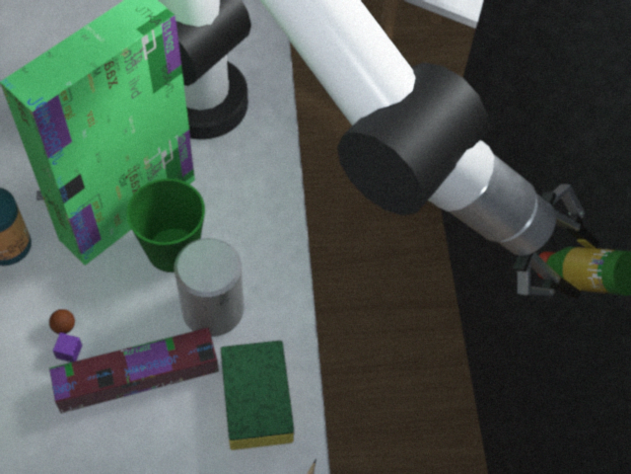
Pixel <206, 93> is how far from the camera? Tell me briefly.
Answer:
Close to 1230 millimeters.
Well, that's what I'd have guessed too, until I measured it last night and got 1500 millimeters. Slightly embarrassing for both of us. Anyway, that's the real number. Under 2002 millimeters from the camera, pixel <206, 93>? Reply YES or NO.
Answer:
YES
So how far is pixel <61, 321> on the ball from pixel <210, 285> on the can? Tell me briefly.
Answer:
235 millimeters
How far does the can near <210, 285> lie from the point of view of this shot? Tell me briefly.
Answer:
It's 1266 millimeters away.
